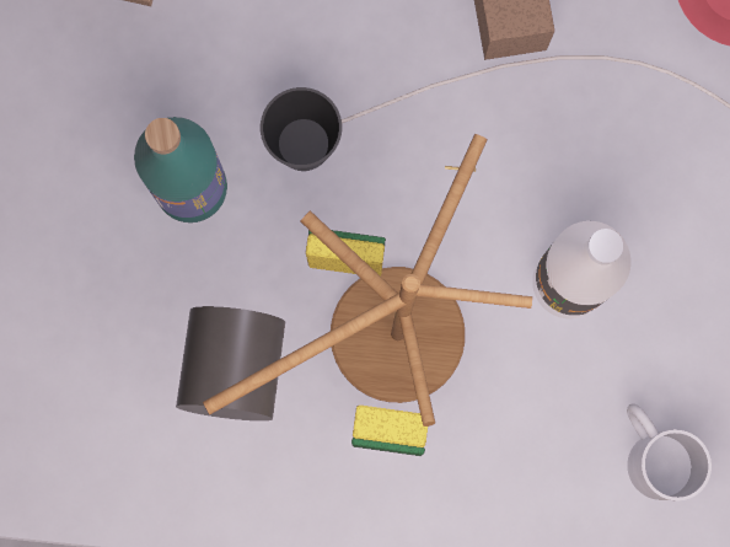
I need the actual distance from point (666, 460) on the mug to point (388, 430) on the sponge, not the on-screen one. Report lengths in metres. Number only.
0.4
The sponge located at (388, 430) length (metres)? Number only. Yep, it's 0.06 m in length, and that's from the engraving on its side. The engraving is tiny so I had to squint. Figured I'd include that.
0.06
